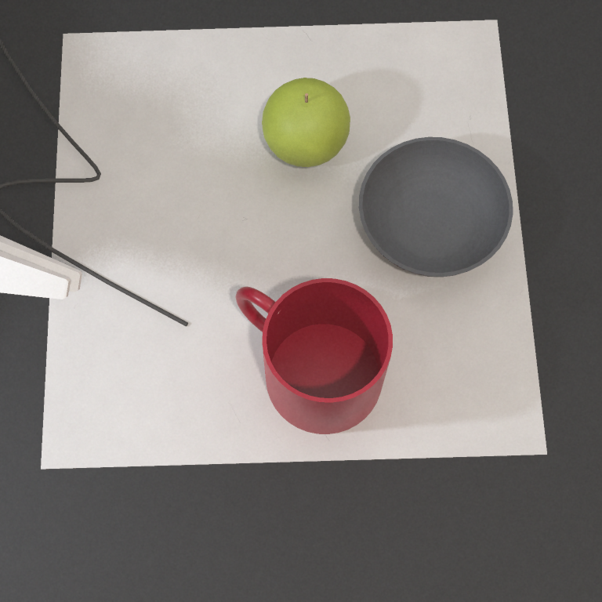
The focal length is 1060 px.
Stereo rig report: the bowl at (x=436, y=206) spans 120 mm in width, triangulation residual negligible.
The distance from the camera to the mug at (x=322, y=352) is 823 mm.
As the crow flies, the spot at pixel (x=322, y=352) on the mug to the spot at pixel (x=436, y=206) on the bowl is 156 mm.
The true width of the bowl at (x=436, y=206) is 120 mm.
